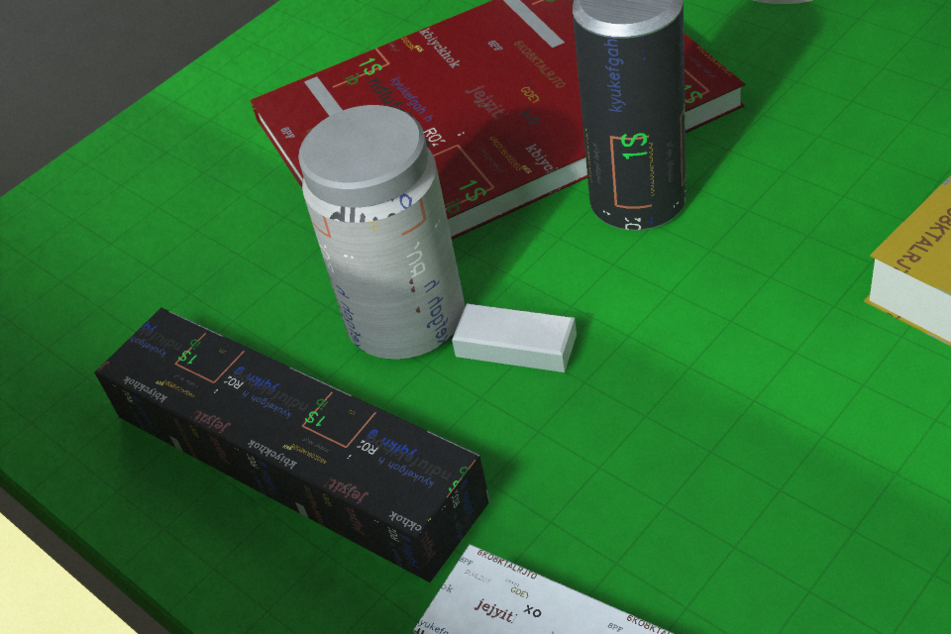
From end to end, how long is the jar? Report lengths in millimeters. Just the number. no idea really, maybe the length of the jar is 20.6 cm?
128

